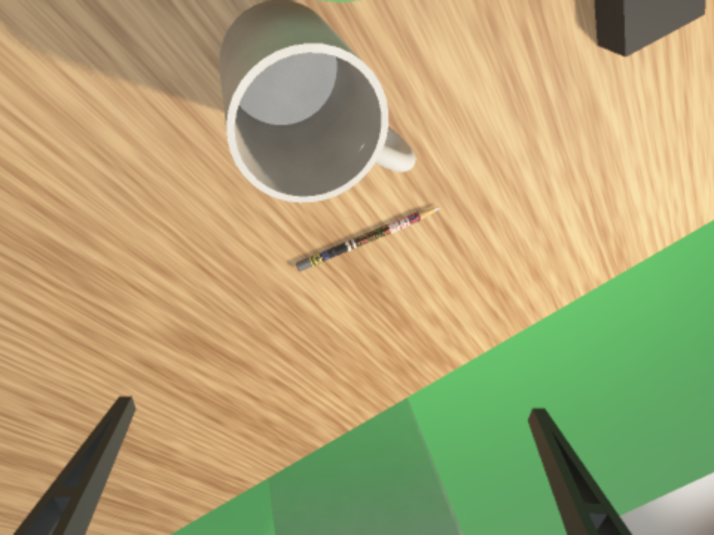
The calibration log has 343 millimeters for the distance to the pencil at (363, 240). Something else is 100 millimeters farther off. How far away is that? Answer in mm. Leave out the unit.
443
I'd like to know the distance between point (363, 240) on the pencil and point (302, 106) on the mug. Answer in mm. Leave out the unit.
108
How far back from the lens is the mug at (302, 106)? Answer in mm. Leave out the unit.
274
